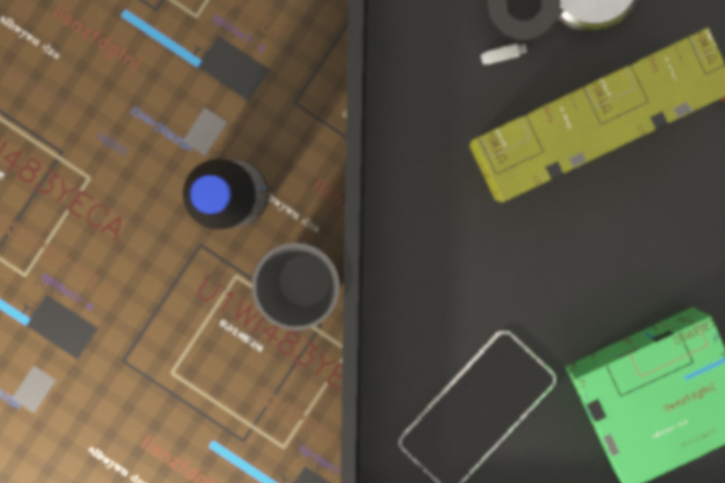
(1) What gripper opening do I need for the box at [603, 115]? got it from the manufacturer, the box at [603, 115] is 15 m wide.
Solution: About 0.053 m, going by the photo. Is 15 m a typo?
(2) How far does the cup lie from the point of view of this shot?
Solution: 1.307 m.
